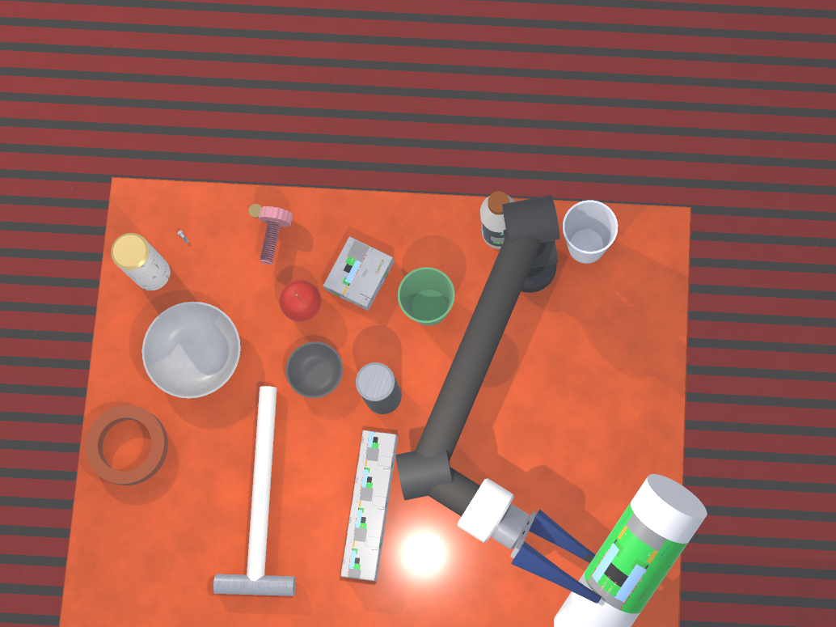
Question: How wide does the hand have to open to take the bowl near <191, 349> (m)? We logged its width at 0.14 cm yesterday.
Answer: It looks closer to 0.14 meters, so I'd double-check that 0.14 cm.

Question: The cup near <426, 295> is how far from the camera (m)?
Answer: 2.13 meters.

